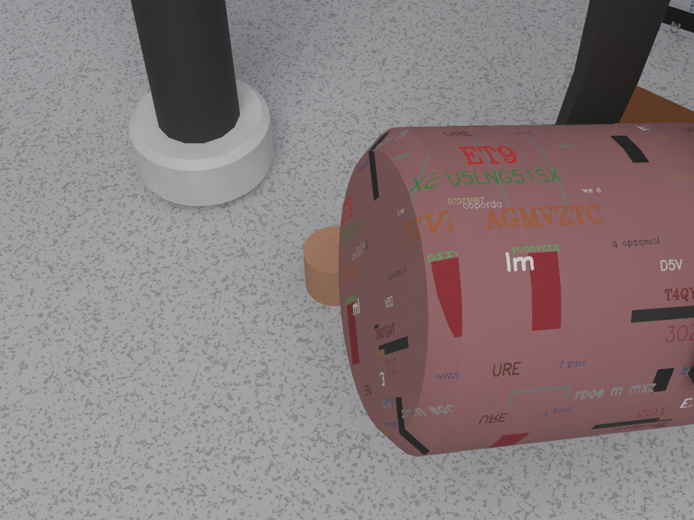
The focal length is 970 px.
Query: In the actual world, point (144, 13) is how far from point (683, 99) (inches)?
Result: 12.6
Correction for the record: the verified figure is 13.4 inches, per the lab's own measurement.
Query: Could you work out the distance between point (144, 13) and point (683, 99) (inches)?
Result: 13.4
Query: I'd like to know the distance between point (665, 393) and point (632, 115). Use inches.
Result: 12.4
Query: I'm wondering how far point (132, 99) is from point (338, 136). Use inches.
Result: 5.3
